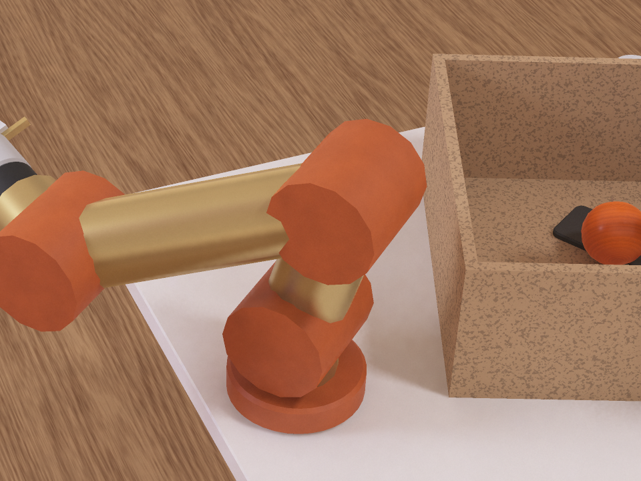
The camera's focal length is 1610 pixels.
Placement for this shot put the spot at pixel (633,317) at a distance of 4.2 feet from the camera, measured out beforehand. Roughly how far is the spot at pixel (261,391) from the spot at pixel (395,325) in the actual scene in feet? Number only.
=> 0.5
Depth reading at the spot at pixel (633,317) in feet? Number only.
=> 4.2
